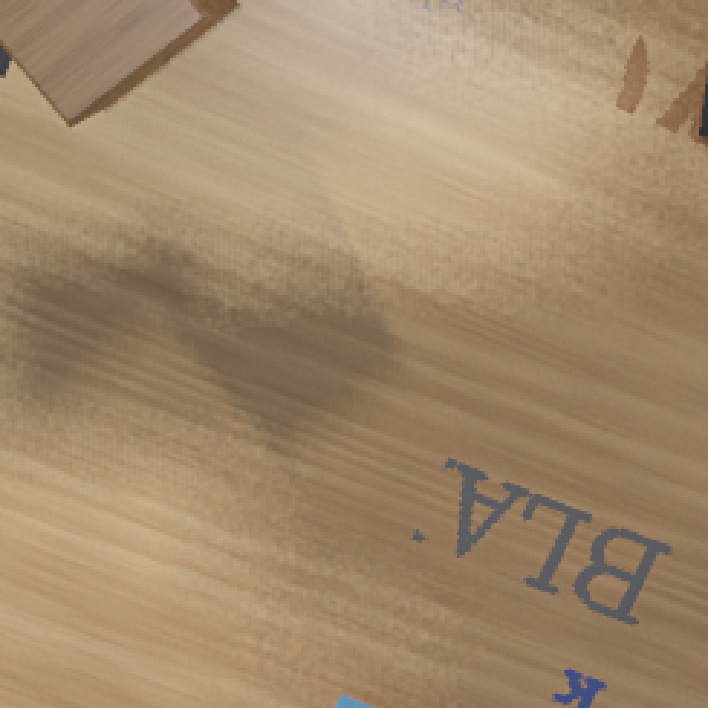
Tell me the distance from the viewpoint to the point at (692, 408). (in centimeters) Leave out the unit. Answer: 31.1
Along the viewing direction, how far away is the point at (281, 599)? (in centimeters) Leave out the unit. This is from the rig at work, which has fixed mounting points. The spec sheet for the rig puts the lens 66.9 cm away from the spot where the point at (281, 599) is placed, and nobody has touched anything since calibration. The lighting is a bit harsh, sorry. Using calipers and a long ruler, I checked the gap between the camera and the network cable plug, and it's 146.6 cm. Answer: 66.9
